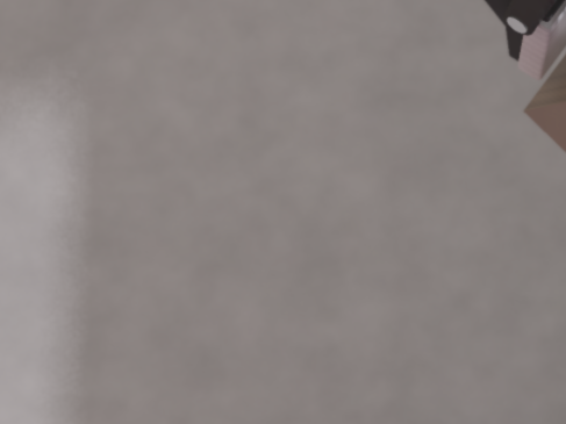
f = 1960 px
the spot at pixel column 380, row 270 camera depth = 54 inches
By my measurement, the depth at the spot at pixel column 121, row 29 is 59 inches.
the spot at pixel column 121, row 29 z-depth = 59 inches
